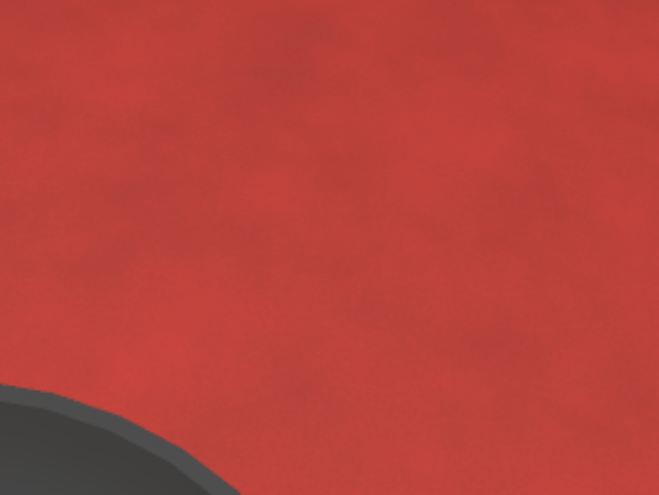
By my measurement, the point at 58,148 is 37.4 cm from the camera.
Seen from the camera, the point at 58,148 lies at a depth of 37.4 cm.
